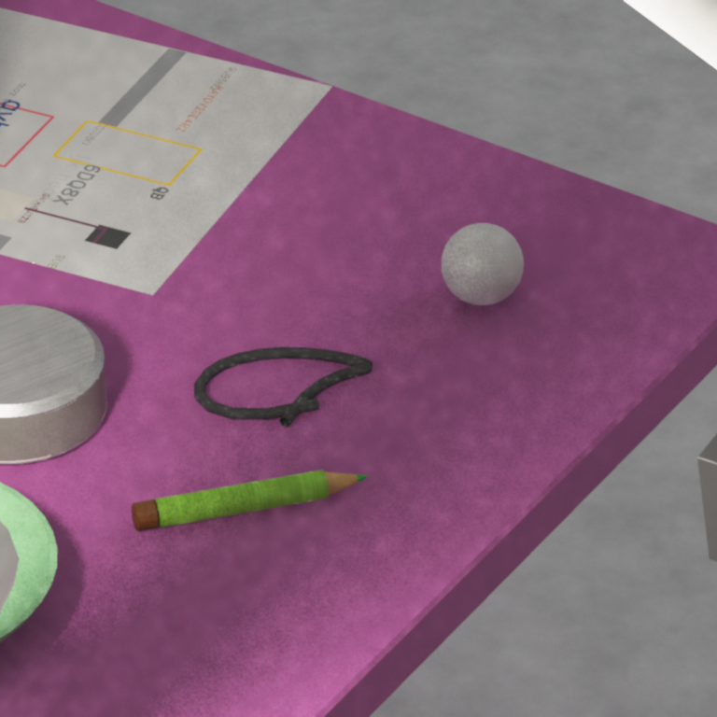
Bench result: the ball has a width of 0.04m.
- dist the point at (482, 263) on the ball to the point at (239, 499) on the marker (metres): 0.19
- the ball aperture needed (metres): 0.04
